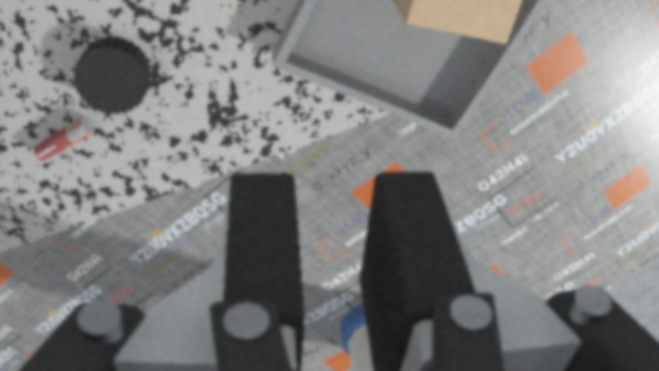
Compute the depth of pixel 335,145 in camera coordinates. 43.9 cm
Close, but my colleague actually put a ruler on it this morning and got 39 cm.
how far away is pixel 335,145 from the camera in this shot 39 cm
